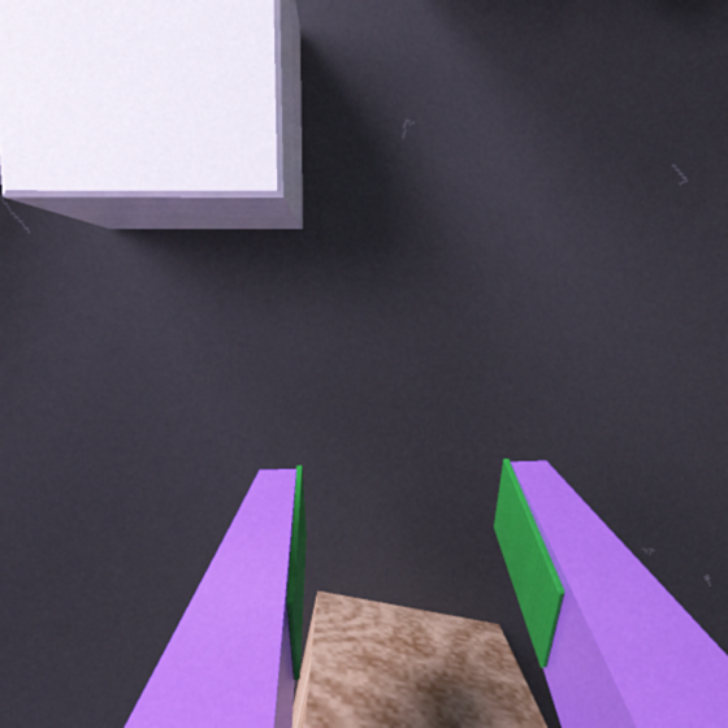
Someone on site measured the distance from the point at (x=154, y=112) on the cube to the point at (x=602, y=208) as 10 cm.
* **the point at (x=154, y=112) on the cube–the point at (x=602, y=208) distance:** 10 cm
